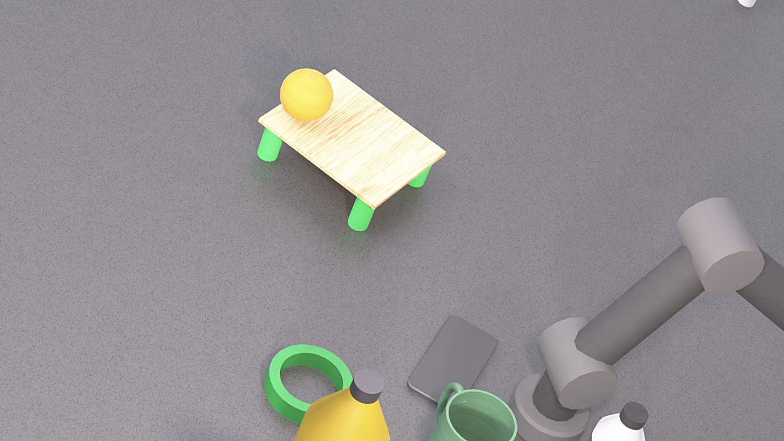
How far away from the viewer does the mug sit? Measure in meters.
2.01 metres
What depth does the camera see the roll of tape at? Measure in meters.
2.07 metres
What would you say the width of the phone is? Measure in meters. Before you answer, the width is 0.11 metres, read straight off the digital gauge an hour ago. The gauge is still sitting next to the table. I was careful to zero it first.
0.11 metres
